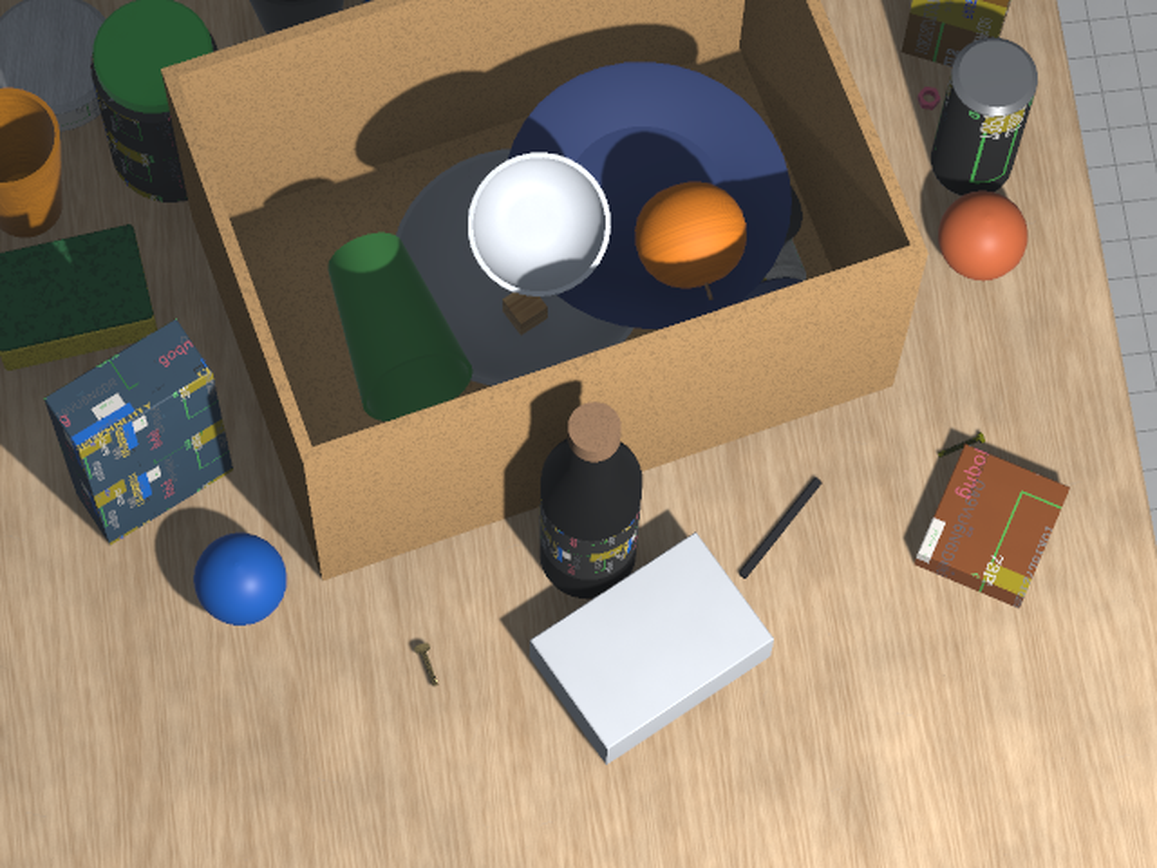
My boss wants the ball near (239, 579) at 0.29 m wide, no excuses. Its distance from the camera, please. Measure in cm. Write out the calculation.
Actual span ≈ 5.6 cm
Edge pixels: (194, 579), (286, 579)
Apparent span = 286 − 194 = 92 px
Focal length ≈ 3780 px
Distance from the camera = focal length × actual span ÷ apparent span = 3780 × 5.6 ÷ 92 = 230.1 cm
